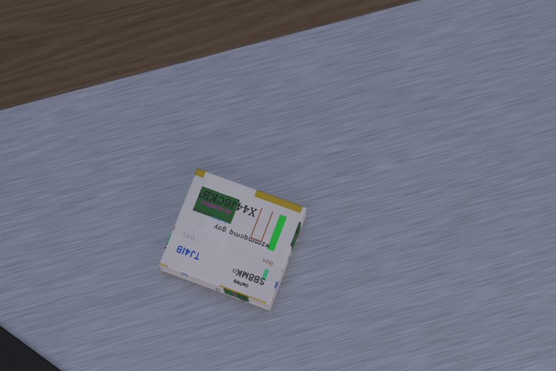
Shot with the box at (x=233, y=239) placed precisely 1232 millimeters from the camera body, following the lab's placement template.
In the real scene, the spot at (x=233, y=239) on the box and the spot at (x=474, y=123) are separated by 255 millimeters, point to point.
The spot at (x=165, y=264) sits 1227 millimeters from the camera.
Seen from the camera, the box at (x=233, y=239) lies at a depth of 1232 millimeters.
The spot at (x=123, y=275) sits 1260 millimeters from the camera.
